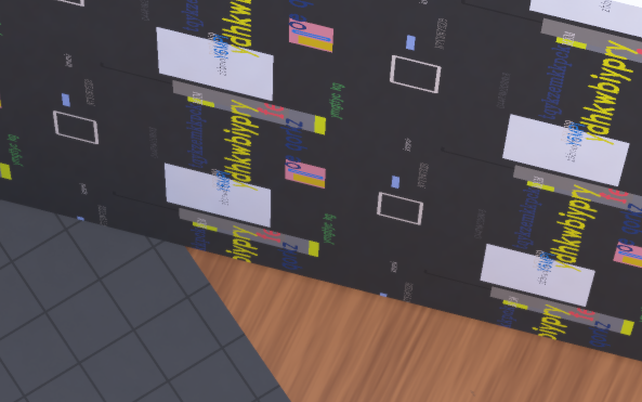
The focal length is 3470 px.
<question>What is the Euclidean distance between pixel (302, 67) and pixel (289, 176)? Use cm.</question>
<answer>6.4 cm.</answer>
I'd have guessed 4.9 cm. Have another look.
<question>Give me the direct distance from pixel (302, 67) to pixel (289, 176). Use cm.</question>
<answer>6.4 cm.</answer>
